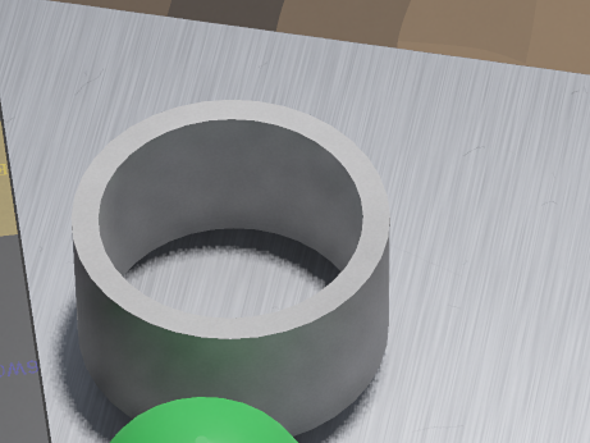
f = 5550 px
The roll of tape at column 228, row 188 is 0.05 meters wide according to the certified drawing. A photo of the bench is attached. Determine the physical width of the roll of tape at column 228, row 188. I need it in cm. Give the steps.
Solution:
True size ≈ 5.0 cm (from the question)
So the width is 5.0 cm.
